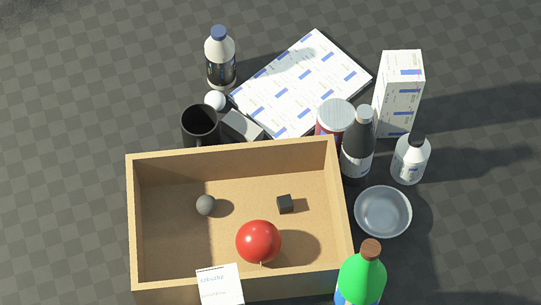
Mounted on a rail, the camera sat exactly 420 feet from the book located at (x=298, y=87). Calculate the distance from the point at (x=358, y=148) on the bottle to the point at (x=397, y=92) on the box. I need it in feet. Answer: 0.4 feet
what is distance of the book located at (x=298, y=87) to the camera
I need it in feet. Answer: That 420 feet doesn't fit this picture. I'd estimate 5.8 feet.
